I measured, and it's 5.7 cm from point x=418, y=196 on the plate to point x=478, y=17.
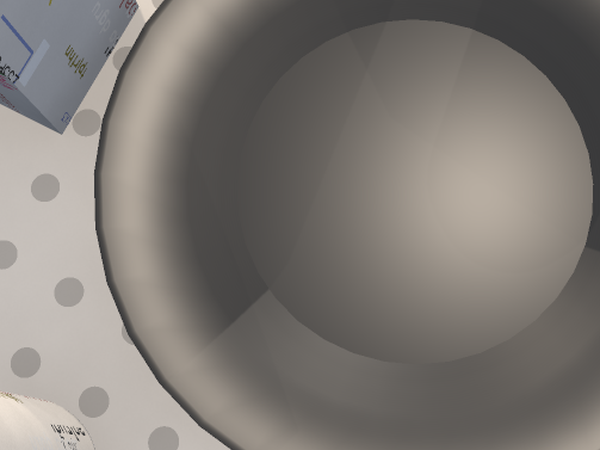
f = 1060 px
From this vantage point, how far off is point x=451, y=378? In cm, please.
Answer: About 28.4 cm.
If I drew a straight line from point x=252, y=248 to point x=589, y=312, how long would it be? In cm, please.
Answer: About 9.4 cm.
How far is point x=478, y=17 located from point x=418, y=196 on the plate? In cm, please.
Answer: 5.7 cm.
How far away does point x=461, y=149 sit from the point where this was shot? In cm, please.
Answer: About 29.9 cm.
